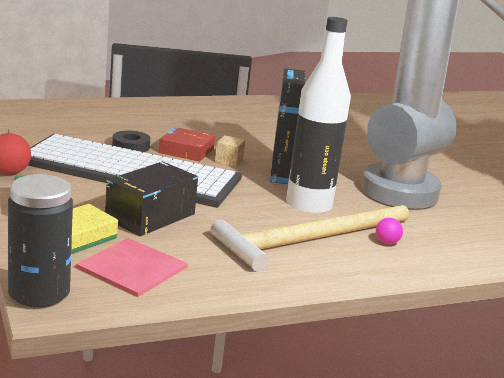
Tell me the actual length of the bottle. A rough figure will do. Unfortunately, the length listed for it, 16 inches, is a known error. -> 12 inches.
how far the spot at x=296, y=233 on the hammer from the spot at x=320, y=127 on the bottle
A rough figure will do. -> 7 inches.
